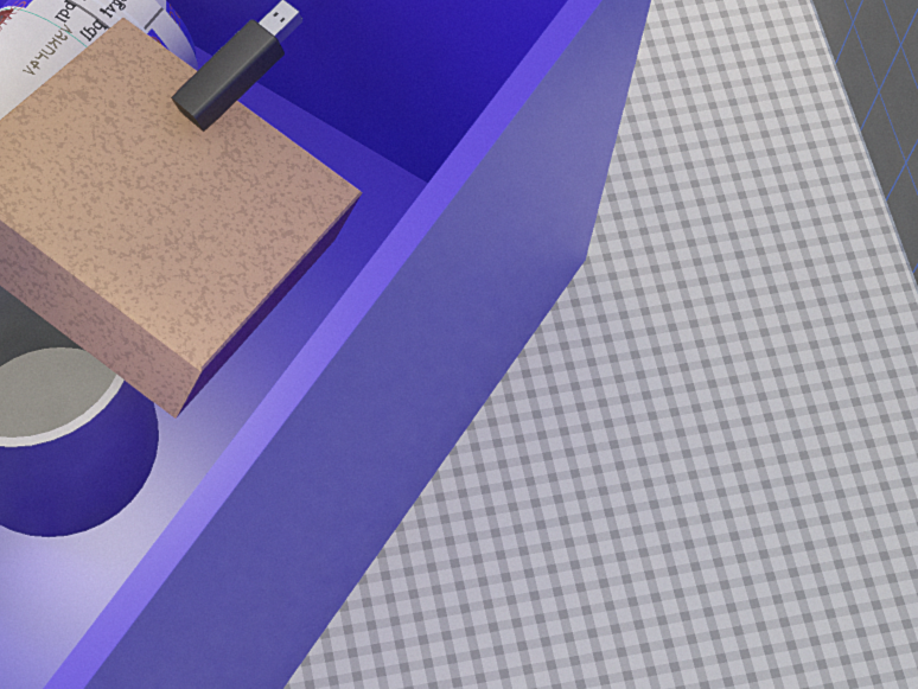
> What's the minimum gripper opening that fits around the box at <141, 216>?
105 mm
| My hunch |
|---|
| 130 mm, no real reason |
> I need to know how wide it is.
105 mm
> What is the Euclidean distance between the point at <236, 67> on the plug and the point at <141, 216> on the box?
61 mm
